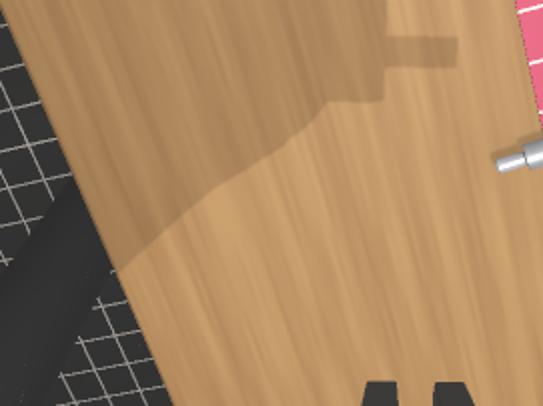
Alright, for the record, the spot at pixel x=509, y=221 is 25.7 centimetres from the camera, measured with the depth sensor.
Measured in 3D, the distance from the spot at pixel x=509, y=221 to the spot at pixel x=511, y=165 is 2.4 centimetres.
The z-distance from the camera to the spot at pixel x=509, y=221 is 25.7 centimetres.
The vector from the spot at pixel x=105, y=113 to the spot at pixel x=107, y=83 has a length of 1 centimetre.
